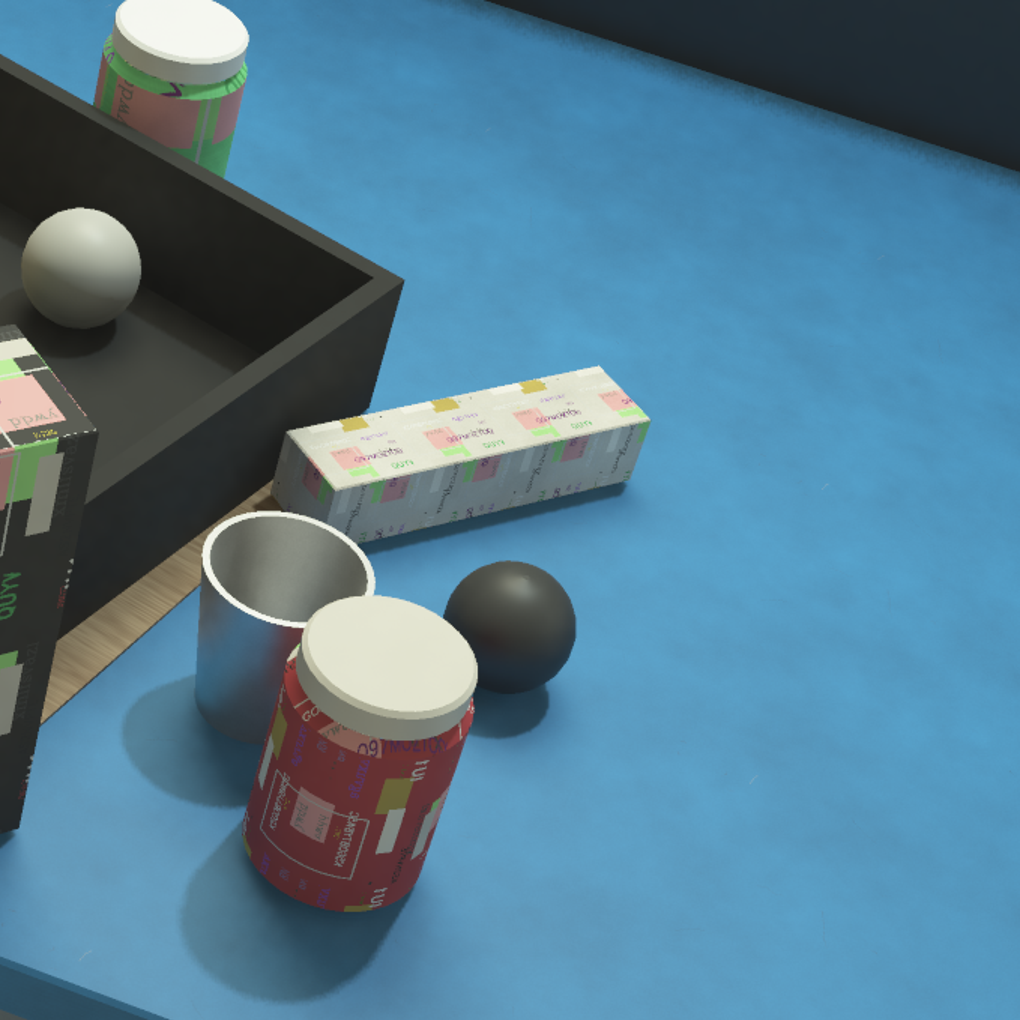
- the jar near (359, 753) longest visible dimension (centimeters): 12.2
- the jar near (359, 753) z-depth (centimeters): 104.5
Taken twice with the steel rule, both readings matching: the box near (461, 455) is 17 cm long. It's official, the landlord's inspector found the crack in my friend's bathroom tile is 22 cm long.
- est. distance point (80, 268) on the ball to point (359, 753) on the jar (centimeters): 33.4
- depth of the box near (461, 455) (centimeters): 117.8
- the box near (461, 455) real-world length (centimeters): 17
